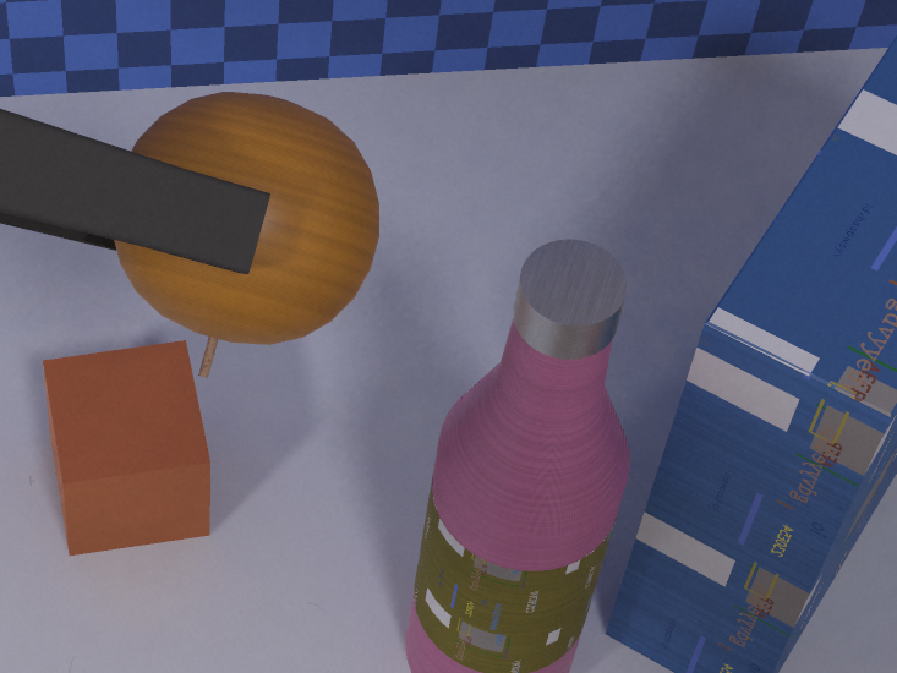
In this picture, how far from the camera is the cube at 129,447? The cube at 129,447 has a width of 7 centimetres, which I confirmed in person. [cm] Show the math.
Real size ≈ 7.0 cm (from the question)
Endpoints: (54, 458), (204, 436)
Apparent size = √((204 - 54)² + (458 - 436)²) = 152 px
Focal length ≈ 2390 px
Distance = focal length × real size / apparent size = 2390 × 7.0 / 152 = 110.1 cm
